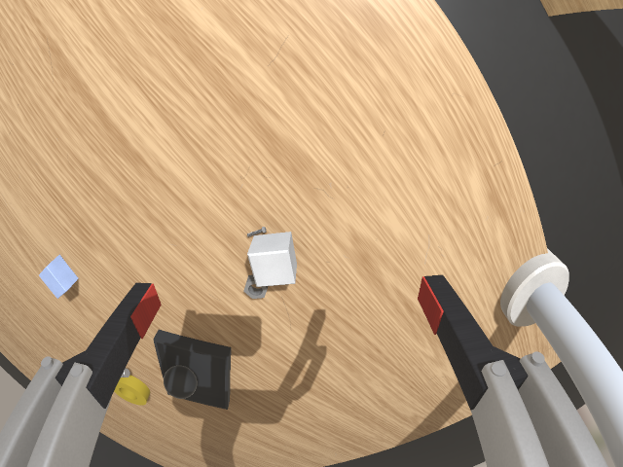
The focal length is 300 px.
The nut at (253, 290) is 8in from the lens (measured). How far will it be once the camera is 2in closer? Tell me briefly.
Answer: That comes to 6in.
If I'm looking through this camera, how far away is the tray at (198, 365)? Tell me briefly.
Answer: The z-distance from the camera to the tray at (198, 365) is 9.9in.
